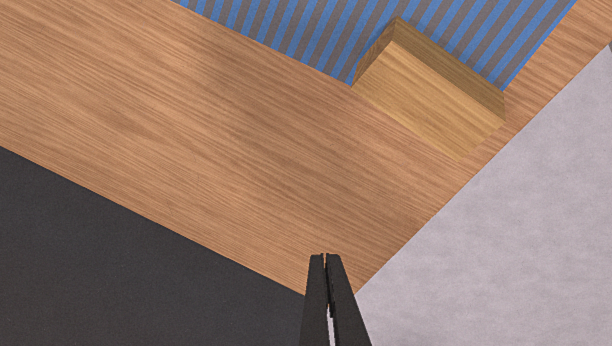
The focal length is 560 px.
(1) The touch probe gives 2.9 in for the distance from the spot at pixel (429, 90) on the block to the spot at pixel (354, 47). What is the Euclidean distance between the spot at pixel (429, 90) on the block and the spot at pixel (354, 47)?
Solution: Straight line: 2.9 in.
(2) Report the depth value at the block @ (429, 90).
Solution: That's 16.1 in.
